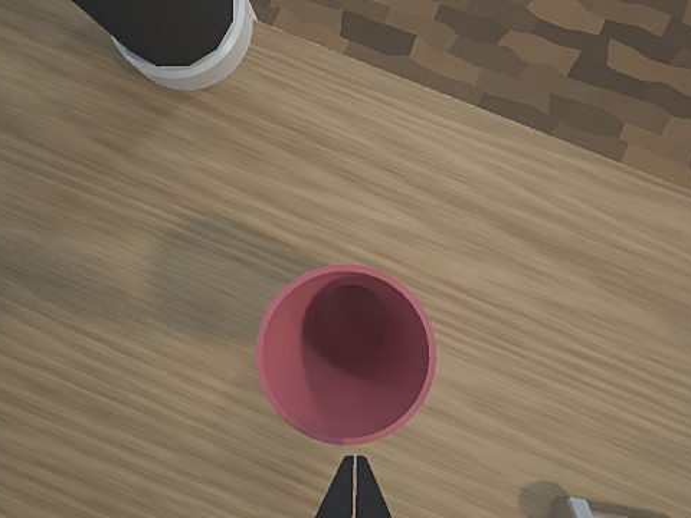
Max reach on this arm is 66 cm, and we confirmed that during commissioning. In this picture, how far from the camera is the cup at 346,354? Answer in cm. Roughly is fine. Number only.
25
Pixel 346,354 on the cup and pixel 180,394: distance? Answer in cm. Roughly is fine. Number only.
12
